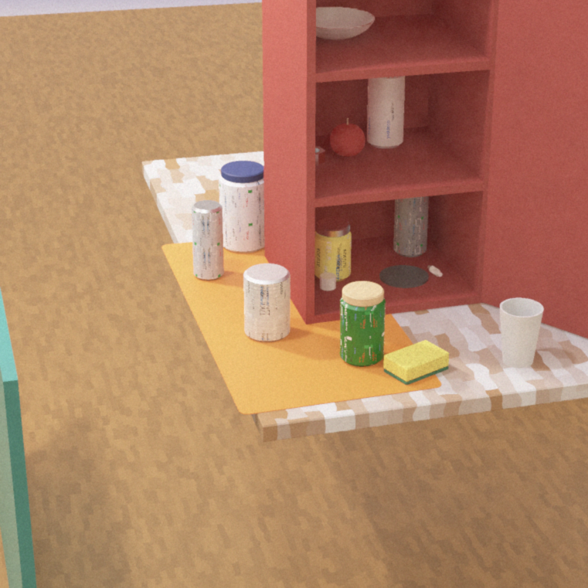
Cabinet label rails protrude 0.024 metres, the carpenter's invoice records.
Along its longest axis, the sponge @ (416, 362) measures 0.1 metres.
